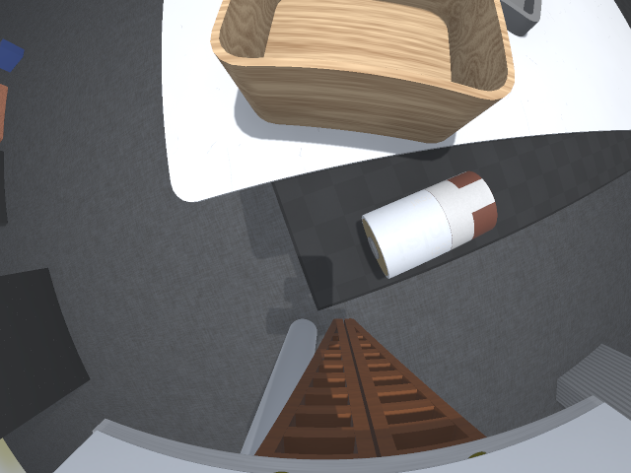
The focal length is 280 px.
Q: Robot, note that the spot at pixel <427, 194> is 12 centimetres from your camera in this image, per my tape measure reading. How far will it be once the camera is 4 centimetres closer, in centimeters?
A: 8
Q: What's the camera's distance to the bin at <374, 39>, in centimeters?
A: 14
